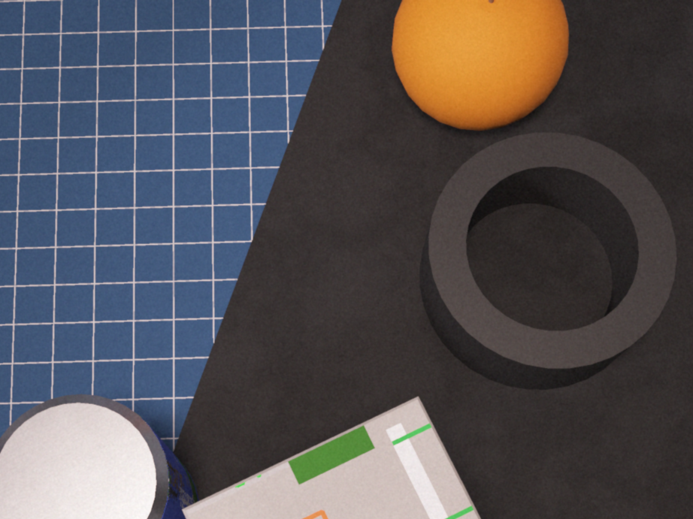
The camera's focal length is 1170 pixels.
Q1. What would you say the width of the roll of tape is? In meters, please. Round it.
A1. Roughly 0.12 metres.

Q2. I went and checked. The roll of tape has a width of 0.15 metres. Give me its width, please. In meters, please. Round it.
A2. 0.15 metres.

